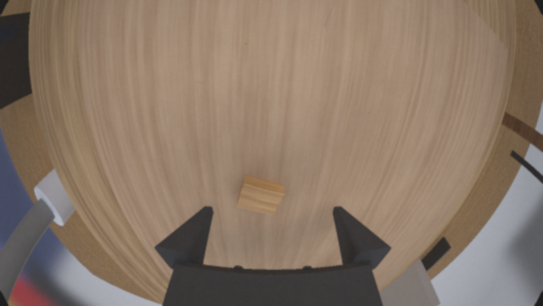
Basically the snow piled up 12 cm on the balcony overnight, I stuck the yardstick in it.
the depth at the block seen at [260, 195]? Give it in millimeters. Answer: Maybe 127 millimeters.
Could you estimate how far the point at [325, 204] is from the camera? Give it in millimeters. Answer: Somewhere near 150 millimeters.
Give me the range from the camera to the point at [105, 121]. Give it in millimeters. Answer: Roughly 109 millimeters.
